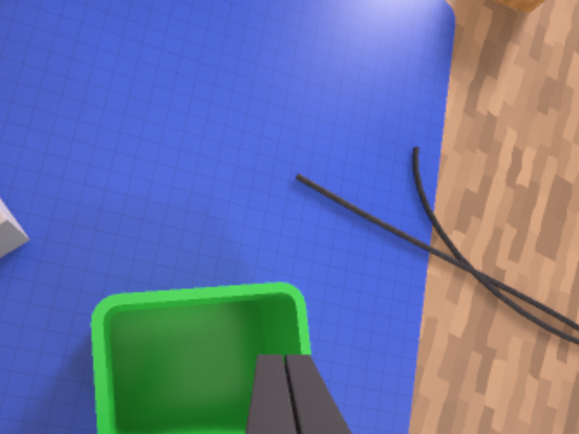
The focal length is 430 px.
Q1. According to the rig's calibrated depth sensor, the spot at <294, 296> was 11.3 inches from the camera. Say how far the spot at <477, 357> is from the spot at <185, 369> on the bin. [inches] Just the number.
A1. 11.4

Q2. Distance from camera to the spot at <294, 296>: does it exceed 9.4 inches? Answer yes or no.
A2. Yes.

